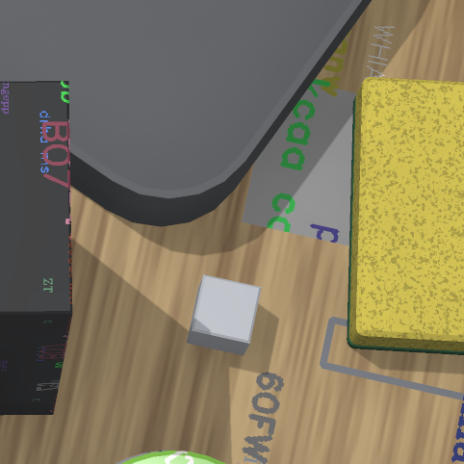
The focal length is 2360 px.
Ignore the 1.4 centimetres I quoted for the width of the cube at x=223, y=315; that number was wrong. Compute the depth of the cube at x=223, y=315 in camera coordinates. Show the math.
Actual size ≈ 2.5 cm
Opposite edges: (193, 308), (253, 321)
Apparent size = √((253 − 193)² + (321 − 308)²) = 61 px
Distance = focal length × actual size ÷ apparent size = 2360 × 2.5 ÷ 61 = 96.7 cm
